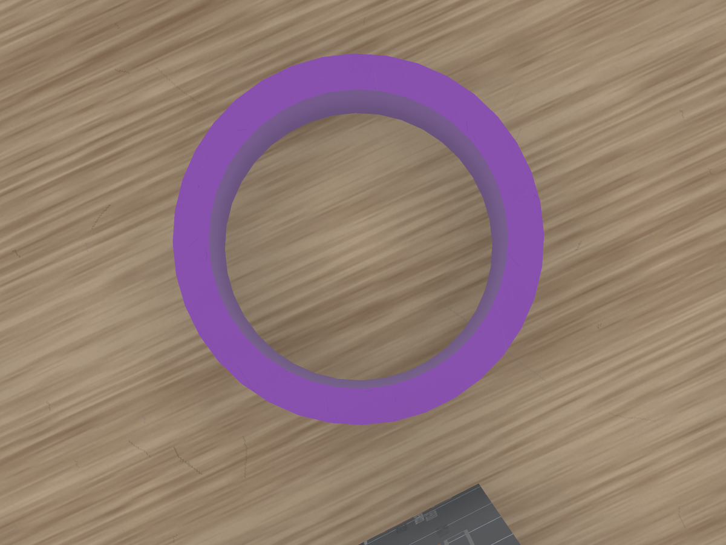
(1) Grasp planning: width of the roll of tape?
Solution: 3.7 in
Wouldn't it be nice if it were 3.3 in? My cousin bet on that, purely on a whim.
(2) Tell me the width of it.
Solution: 3.7 in
